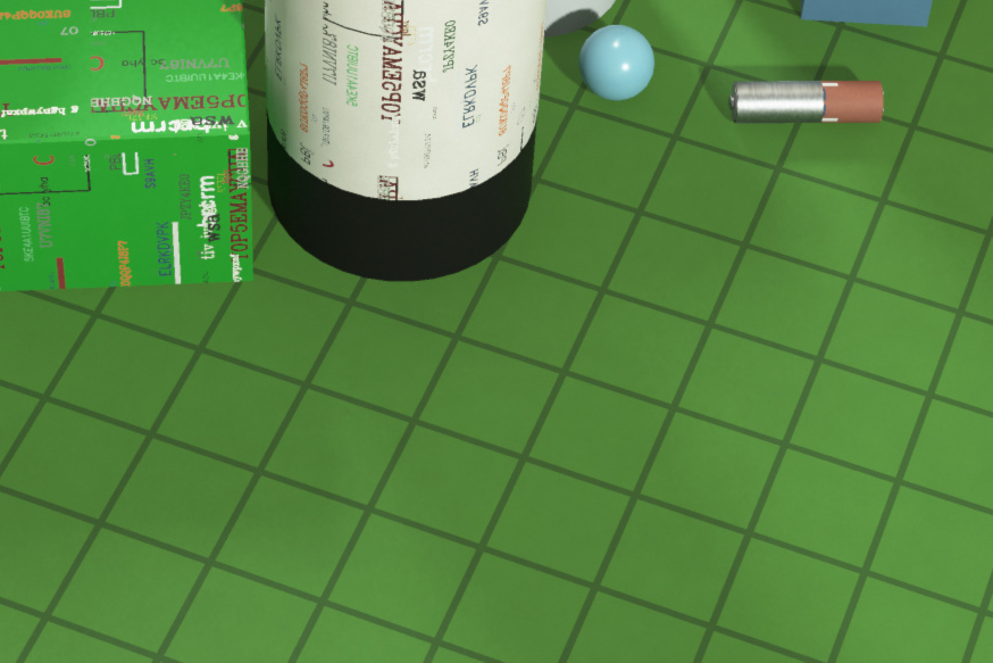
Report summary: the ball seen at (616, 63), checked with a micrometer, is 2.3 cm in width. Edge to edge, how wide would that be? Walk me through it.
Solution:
Actual size = 2.3 cm (your figure)
There's nothing to calculate: the width is 2.3 cm.
